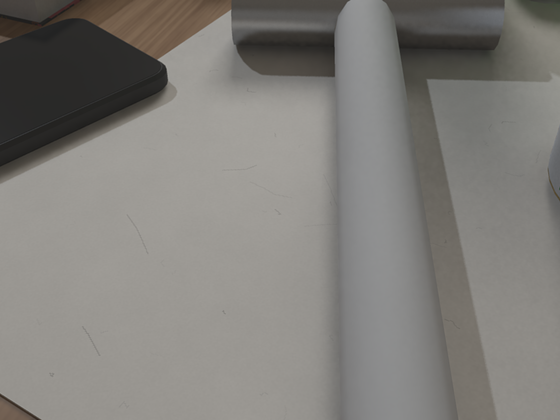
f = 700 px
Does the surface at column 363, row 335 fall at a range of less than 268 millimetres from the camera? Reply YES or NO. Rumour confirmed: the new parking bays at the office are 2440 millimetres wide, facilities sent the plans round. YES
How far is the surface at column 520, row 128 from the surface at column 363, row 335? Around 135 millimetres, point to point.
